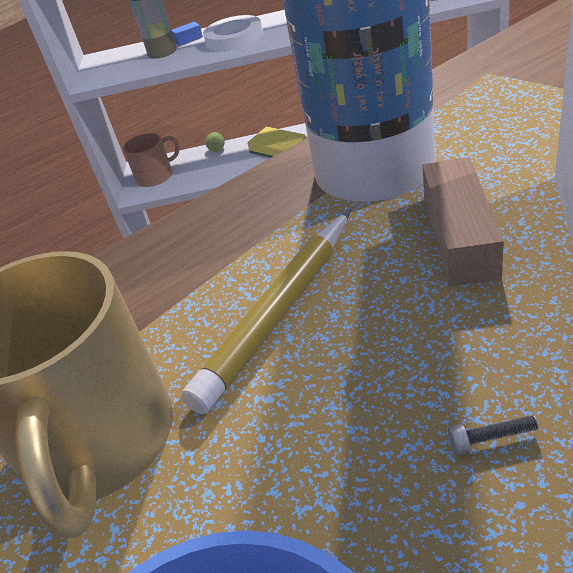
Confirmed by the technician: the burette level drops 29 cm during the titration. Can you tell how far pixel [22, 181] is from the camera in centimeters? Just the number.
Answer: 218.9
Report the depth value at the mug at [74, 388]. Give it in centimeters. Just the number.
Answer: 23.1
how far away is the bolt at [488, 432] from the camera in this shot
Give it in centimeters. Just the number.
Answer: 24.8
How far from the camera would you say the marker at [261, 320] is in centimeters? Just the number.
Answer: 30.9
